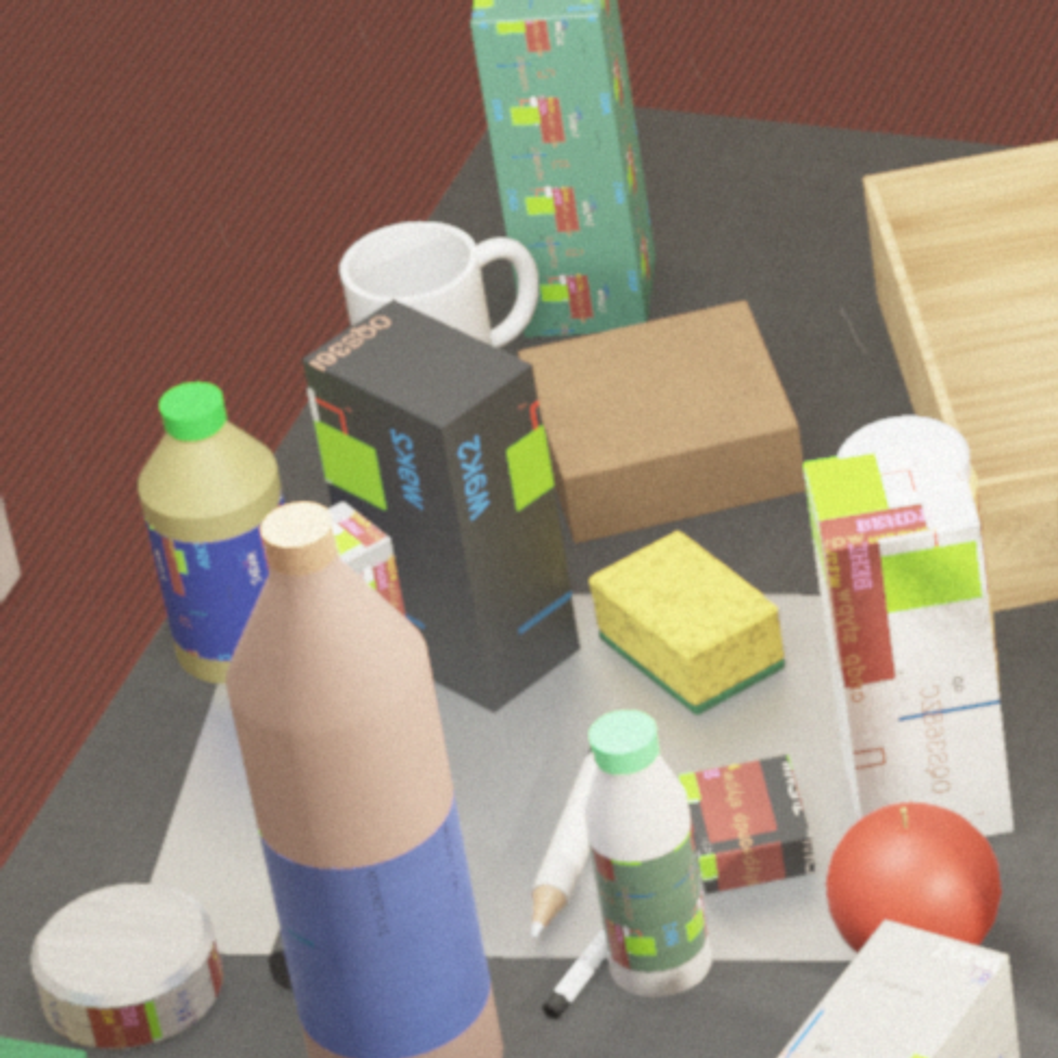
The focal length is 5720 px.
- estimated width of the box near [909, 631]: 0.07 m.
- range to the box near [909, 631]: 2.63 m.
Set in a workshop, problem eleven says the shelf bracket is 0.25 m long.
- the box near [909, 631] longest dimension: 0.17 m.
